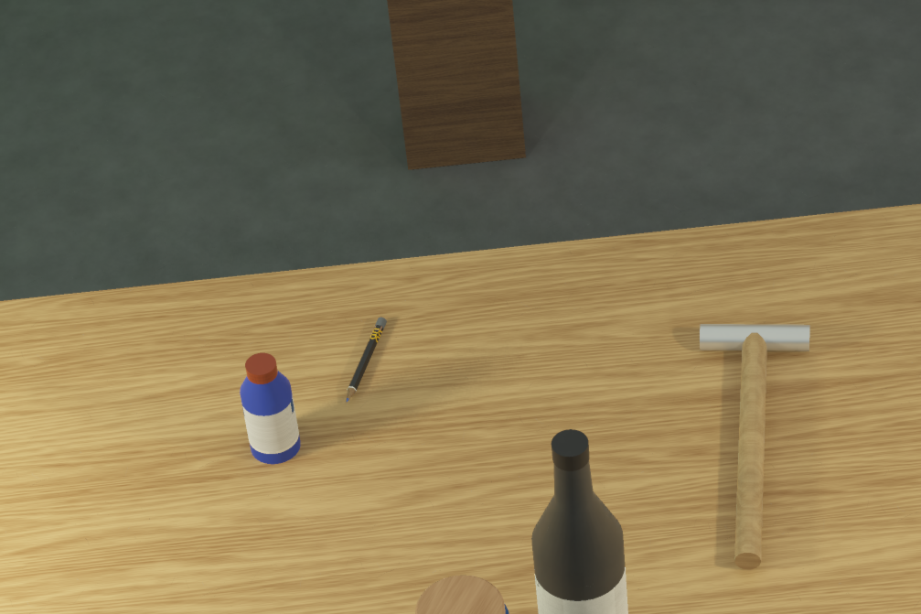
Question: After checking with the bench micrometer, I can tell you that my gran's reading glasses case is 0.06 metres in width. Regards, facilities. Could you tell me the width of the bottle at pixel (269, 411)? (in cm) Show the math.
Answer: Depth ~ 288.8 cm
Opposite edges: (243, 413), (293, 404)
Size in the image = sqrt((293 - 243)**2 + (413 - 404)**2) = 51 px
Focal length ~ 2980 px
Real size = depth * size in the image / focal length = 288.8 * 51 / 2980 = 4.9 cm
